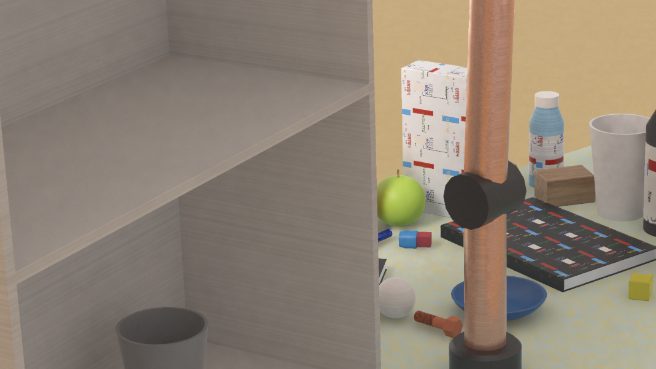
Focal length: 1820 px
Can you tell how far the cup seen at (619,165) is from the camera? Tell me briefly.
Roughly 2.14m.
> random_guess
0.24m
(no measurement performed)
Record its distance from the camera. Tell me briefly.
2.14m from the camera.
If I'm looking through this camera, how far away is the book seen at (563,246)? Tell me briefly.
It's about 2.06m away.
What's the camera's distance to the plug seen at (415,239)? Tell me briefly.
Close to 2.1m.
